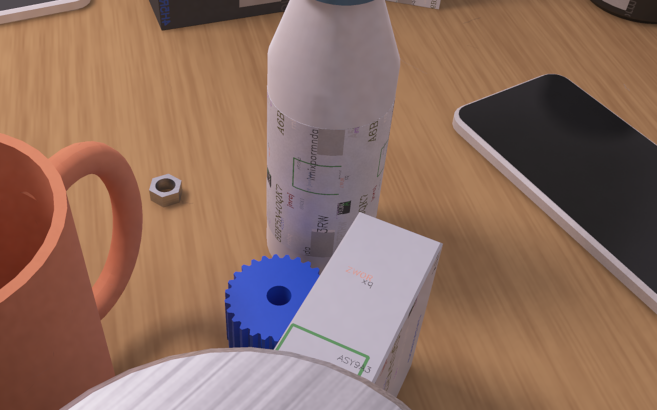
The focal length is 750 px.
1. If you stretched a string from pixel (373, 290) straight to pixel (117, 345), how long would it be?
About 11.5 cm.
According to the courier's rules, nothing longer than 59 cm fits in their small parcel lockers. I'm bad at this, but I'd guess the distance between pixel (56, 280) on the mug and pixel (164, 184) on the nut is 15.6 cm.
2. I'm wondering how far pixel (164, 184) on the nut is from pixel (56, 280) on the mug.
About 16.1 cm.
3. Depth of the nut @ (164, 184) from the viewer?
About 33.7 cm.
